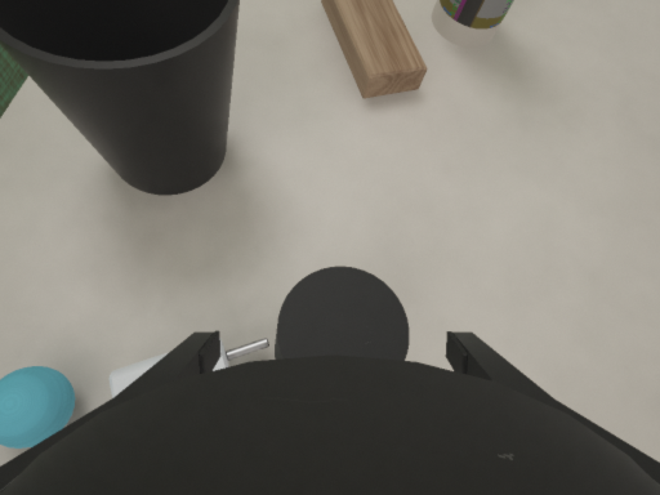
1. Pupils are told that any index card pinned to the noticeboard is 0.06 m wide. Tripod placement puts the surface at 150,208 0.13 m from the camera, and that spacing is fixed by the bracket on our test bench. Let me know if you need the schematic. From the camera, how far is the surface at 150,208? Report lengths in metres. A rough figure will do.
It's 0.13 m.
